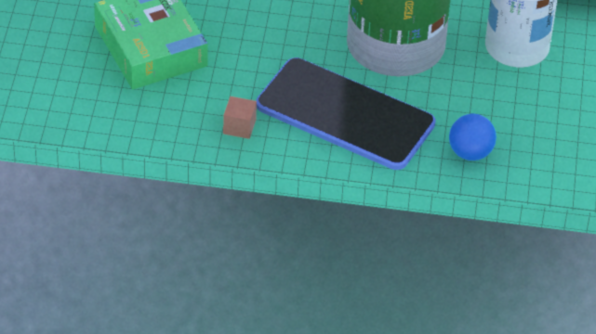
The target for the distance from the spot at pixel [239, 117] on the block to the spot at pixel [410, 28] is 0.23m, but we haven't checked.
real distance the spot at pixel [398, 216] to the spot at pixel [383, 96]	0.99m
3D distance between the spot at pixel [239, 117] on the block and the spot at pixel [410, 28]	0.17m
